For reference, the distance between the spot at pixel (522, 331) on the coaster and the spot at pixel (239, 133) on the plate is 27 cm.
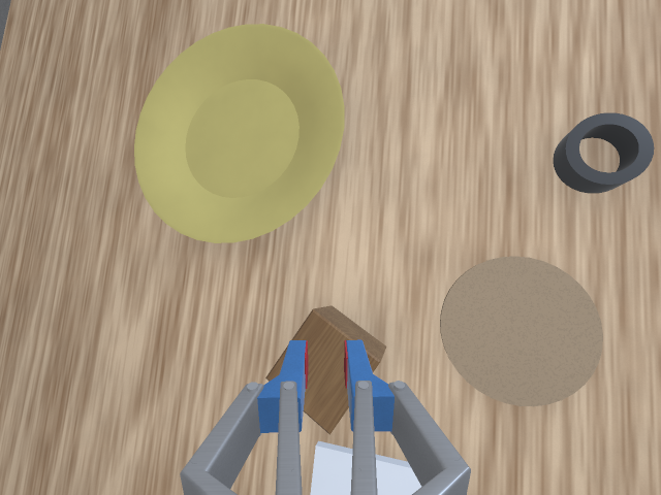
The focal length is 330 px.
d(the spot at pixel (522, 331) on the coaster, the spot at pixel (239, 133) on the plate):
27 cm.
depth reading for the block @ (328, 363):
19.3 cm.
